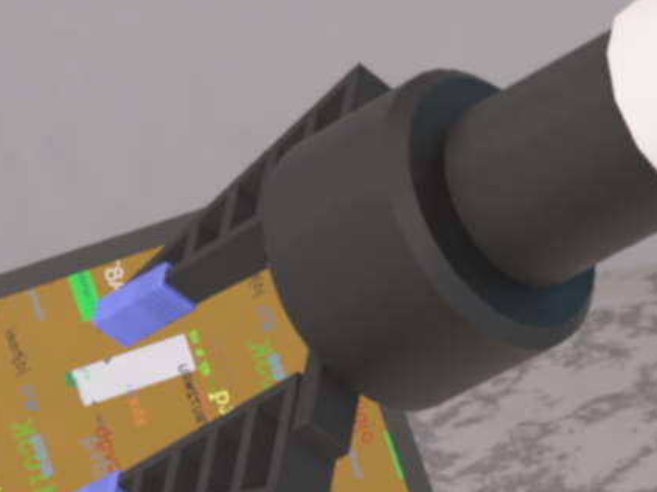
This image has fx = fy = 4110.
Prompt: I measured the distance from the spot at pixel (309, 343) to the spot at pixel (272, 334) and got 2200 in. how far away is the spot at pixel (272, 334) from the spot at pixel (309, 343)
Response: About 23.9 in, going by the photo. Is 2200 in a typo?

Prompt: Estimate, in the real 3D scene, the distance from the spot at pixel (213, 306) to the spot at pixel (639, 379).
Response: 95.1 in

